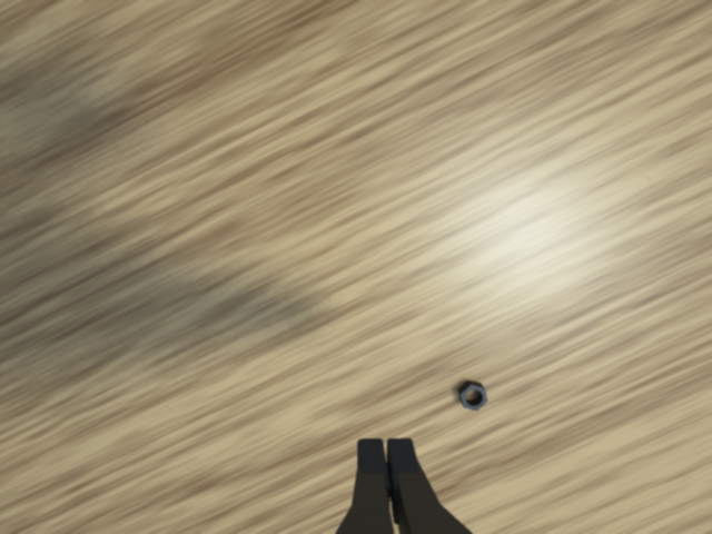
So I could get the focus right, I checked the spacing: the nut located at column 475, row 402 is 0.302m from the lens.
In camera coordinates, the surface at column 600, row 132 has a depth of 0.278m.
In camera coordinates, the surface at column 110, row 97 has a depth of 0.267m.
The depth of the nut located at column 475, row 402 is 0.302m.
